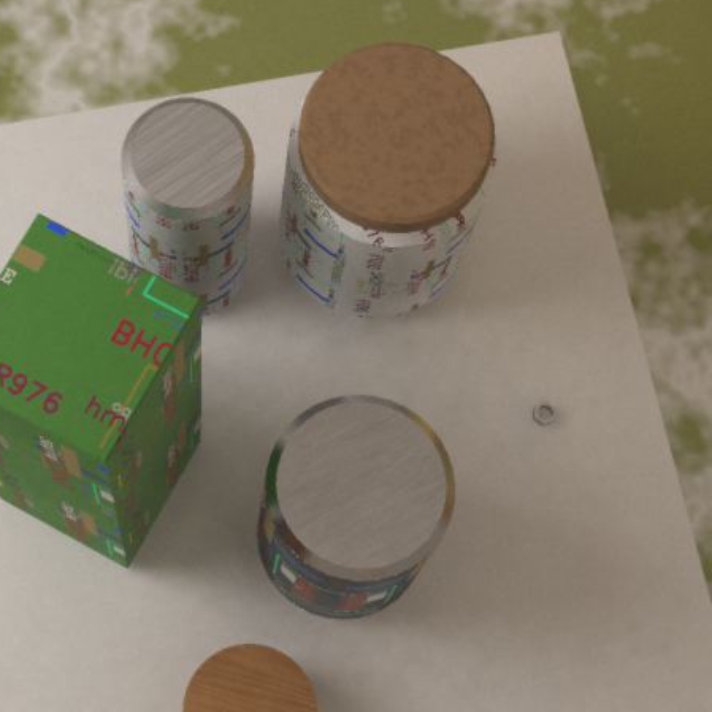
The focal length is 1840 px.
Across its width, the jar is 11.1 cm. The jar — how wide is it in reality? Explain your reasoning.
Physical size ≈ 11.1 cm (given)
There's nothing to calculate: the width is 11.1 cm.
